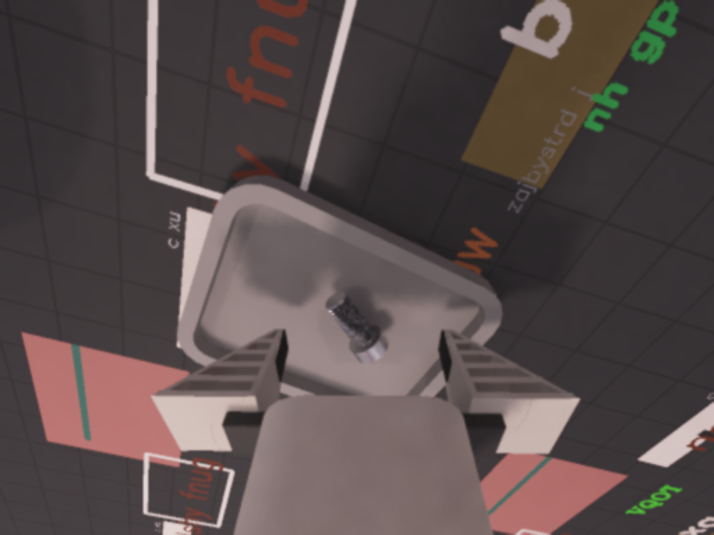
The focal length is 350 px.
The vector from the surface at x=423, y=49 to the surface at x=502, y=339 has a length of 14.6 centimeters.
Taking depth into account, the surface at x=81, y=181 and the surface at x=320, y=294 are 11.6 centimeters apart.
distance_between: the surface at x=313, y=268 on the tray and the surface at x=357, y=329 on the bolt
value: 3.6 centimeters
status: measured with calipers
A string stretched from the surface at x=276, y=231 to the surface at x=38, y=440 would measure 25.8 centimeters.
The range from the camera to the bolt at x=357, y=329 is 16.5 centimeters.
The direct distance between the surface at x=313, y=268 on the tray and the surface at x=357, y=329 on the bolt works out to 3.6 centimeters.
